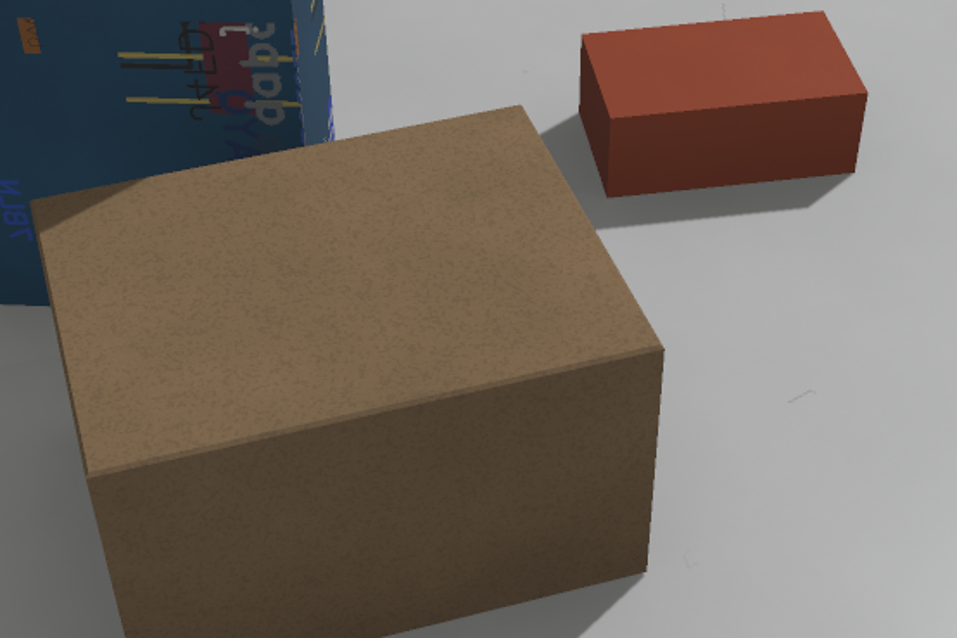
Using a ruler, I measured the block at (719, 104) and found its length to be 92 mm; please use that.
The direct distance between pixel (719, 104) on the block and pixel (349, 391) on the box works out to 214 mm.
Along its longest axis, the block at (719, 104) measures 92 mm.
